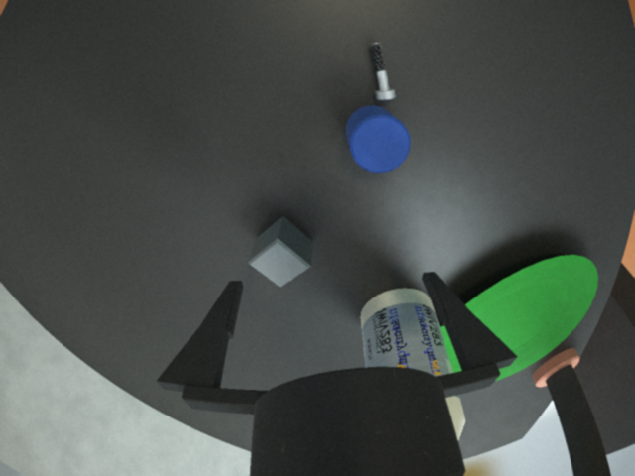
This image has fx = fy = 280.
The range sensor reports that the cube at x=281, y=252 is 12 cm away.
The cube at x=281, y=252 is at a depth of 12 cm.
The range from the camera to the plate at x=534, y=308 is 17.1 cm.
